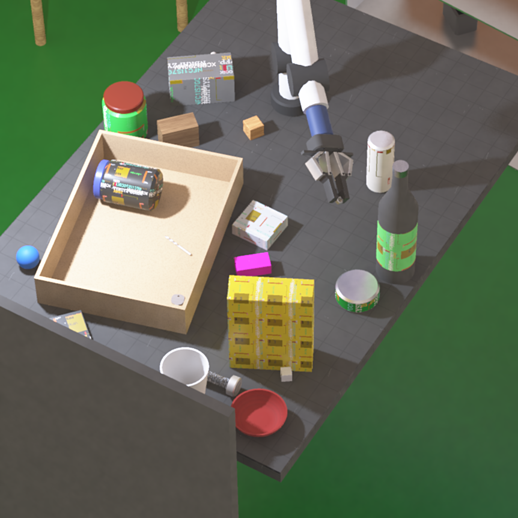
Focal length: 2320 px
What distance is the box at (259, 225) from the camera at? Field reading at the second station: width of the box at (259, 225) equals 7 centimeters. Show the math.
Actual size = 7.0 cm (as stated)
Endpoints: (240, 215), (279, 234)
Apparent size = √((279 - 240)² + (234 - 215)²) = 43 px
Distance from the camera = focal length × actual size / apparent size = 2320 × 7.0 / 43 = 377.7 cm
